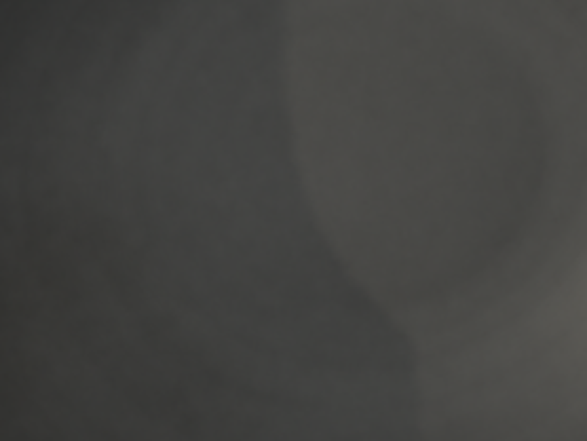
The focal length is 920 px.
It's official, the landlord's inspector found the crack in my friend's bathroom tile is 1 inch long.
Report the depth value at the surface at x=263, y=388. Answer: 7.5 inches
